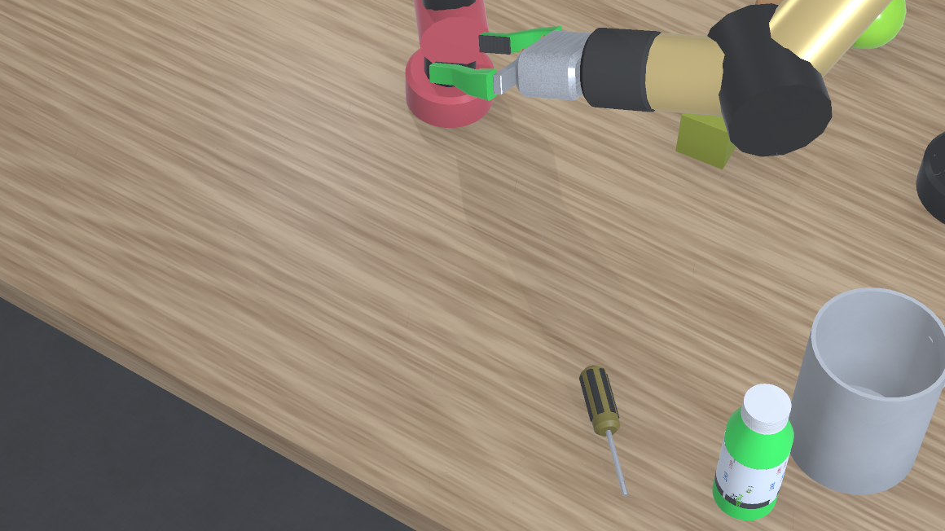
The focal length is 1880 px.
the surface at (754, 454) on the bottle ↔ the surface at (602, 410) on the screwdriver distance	0.128 m
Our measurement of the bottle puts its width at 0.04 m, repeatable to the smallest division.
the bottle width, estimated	0.04 m
